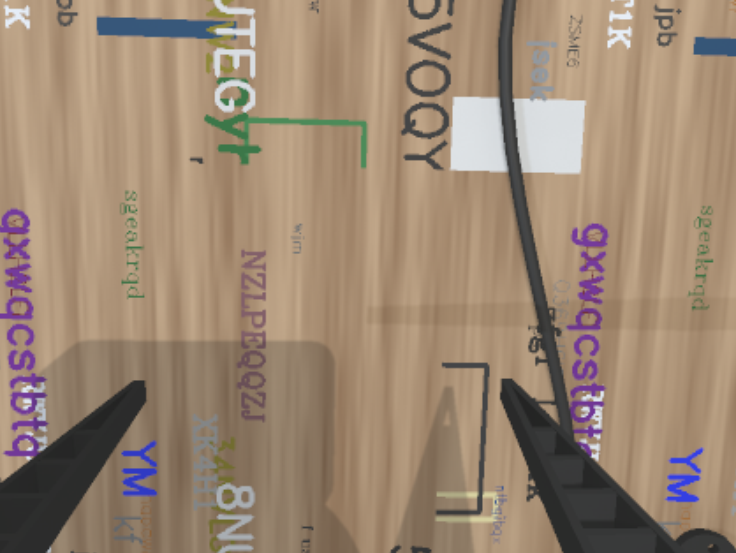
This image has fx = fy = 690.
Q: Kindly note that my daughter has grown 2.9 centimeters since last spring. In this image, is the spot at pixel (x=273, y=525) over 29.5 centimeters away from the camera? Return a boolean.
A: False
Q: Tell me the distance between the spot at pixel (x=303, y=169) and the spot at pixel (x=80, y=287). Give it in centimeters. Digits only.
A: 8.1
